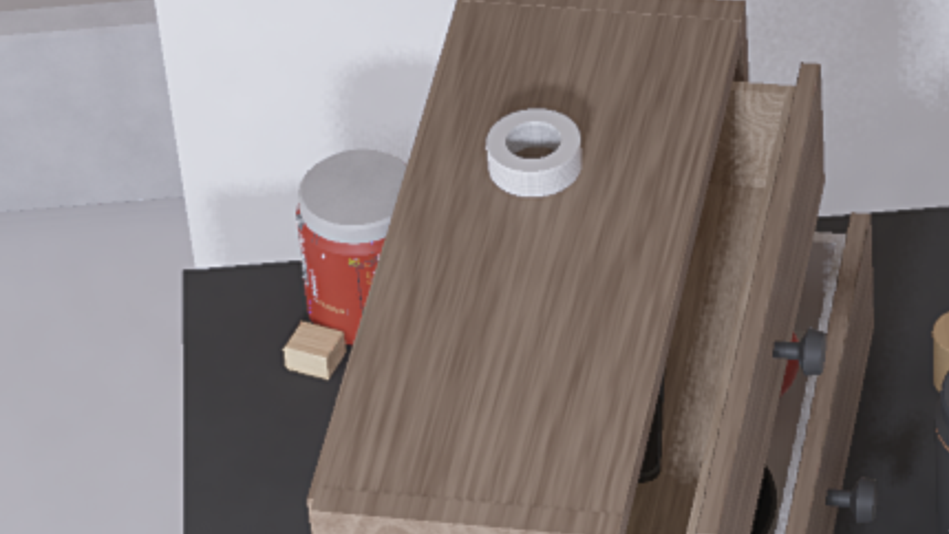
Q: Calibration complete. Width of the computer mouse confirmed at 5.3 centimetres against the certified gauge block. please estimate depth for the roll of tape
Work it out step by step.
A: Actual span: about 5.1 cm
Endpoints: (488, 152), (579, 152)
Span in pixels = 579 - 488 = 91 px
Focal length: about 5160 px
Distance = focal length * actual span / span in pixels = 5160 * 5.1 / 91 = 289.2 cm
